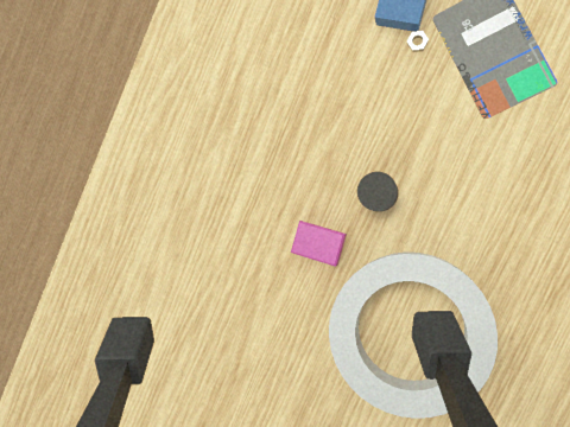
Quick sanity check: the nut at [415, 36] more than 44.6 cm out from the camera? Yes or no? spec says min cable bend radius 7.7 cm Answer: no
